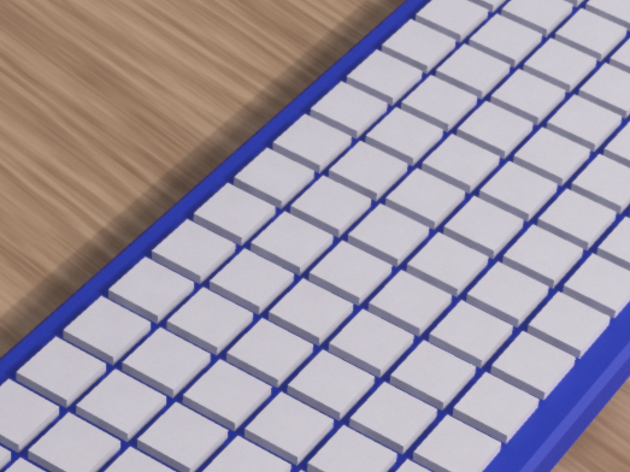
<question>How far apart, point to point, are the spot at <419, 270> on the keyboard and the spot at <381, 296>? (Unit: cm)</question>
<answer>around 1.5 cm</answer>
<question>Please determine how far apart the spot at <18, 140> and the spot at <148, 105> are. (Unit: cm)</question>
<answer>around 4.1 cm</answer>
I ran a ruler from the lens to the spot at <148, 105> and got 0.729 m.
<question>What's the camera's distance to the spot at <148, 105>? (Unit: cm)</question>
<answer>72.9 cm</answer>
